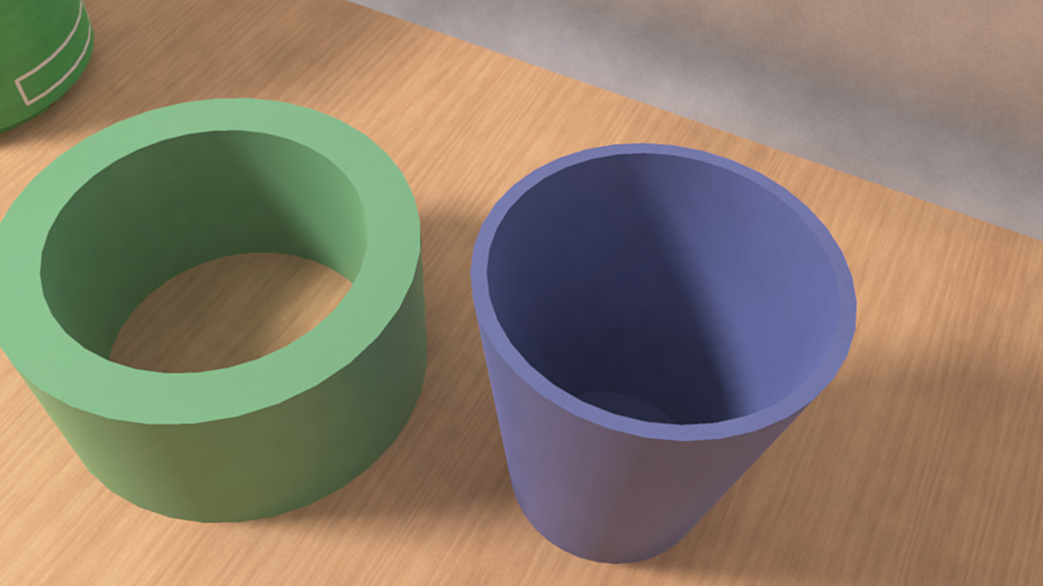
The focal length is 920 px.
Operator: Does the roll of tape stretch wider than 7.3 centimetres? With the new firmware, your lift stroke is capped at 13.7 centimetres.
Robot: Yes.
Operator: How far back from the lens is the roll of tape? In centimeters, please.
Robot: 26 centimetres.
